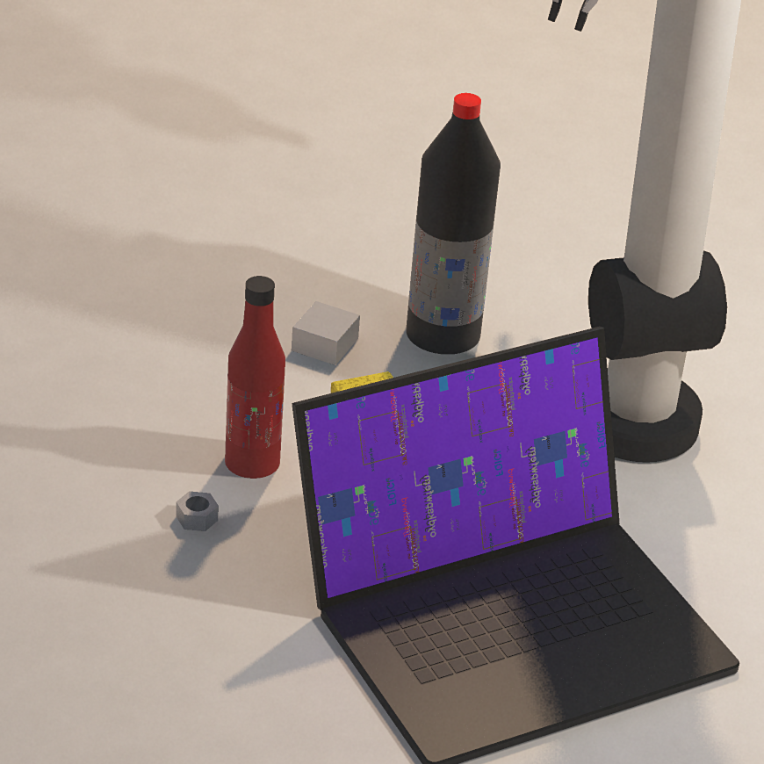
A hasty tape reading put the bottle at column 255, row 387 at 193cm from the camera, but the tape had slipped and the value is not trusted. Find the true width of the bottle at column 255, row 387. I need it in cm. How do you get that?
Distance ≈ 235.8 cm
Endpoints: (227, 376), (283, 378)
Span in the image = √((283 − 227)² + (378 − 376)²) = 56 px
Focal length ≈ 2260 px
Actual span = distance × span in the image / focal length = 235.8 × 56 / 2260 = 5.8 cm
